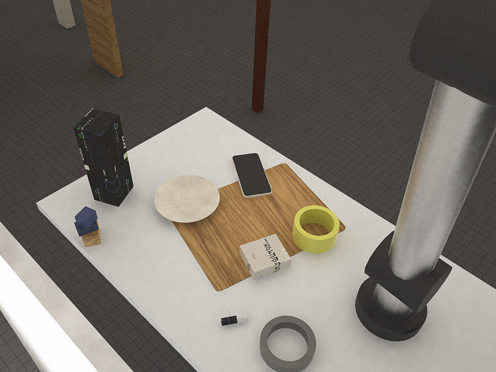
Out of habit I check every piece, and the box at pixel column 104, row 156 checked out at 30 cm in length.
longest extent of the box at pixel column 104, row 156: 30 cm
